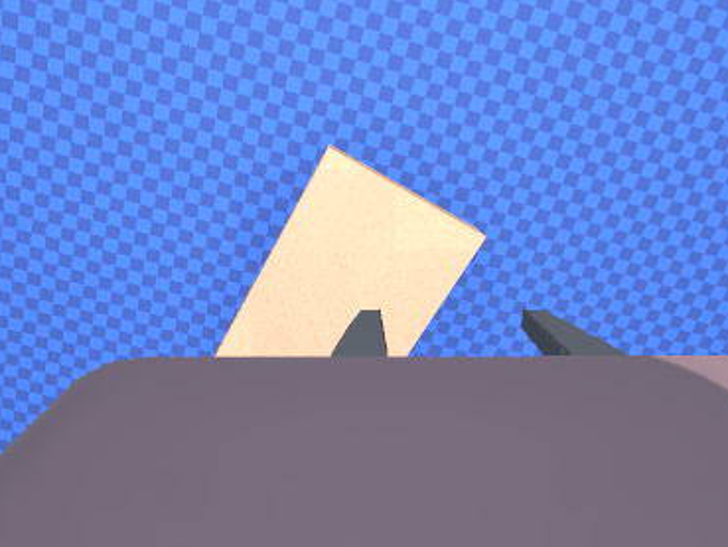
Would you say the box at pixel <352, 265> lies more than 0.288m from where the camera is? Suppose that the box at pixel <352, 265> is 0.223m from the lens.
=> no
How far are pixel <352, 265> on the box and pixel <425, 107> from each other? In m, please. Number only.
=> 0.075
